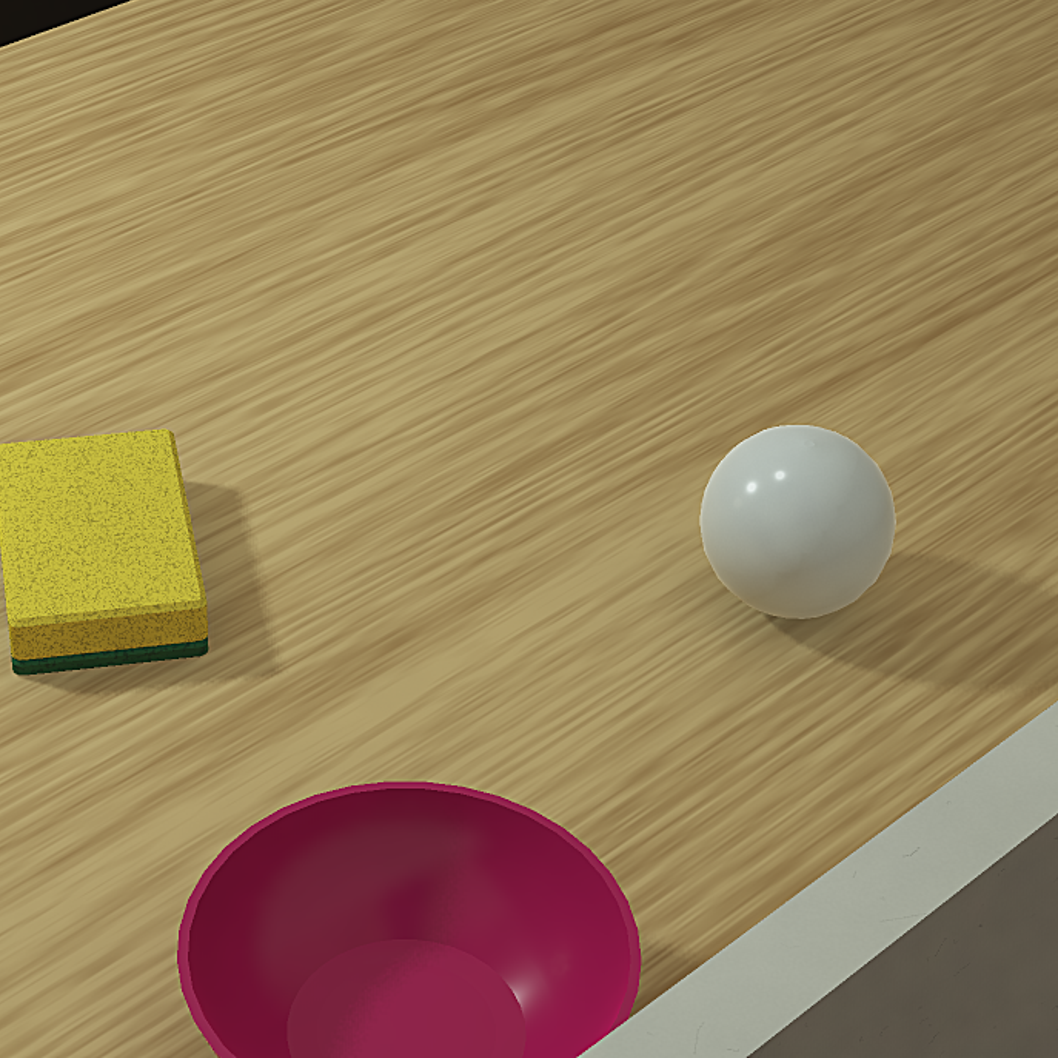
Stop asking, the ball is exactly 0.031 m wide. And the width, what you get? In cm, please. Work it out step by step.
Physical span = 3.1 cm (given)
Answer: 3.1 cm
